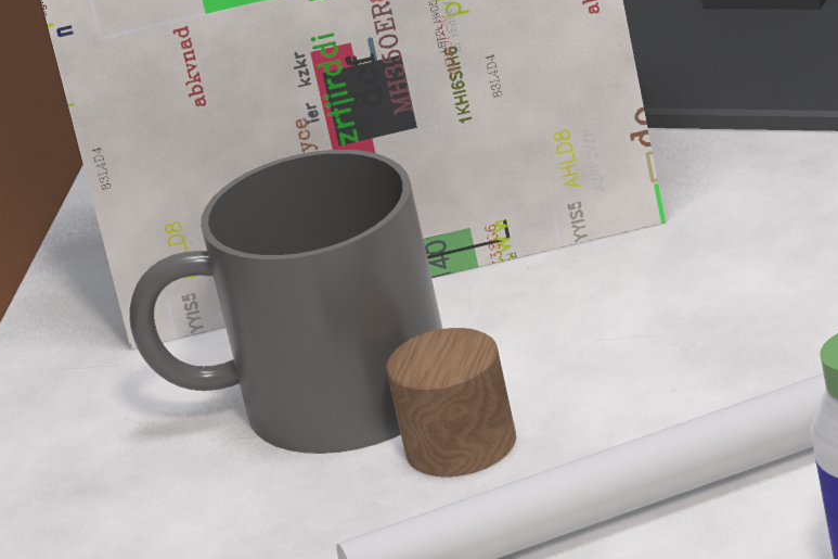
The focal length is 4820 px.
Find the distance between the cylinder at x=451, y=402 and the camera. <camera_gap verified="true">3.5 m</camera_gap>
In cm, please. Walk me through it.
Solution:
Distance ~ 350.0 cm (your figure)
So the depth is 350.0 cm.
